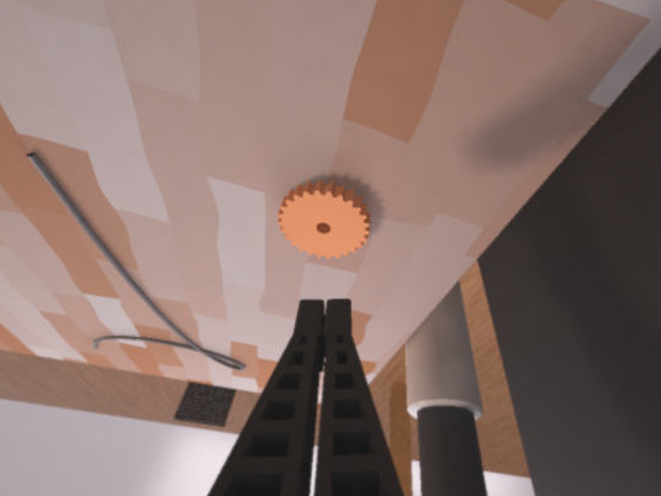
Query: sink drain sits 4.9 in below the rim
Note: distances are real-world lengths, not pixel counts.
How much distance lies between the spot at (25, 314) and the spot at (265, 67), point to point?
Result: Around 15.2 in.
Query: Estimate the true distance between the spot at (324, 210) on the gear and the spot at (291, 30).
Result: Around 3.2 in.
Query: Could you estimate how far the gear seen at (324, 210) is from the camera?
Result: Around 6.7 in.
